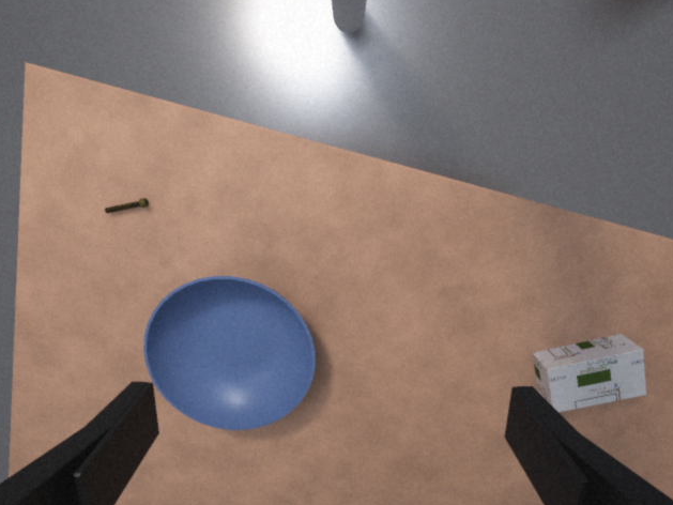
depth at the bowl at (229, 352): 43 cm.
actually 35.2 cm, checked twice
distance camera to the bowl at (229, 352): 35.2 cm.
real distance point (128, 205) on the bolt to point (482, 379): 34.7 cm.
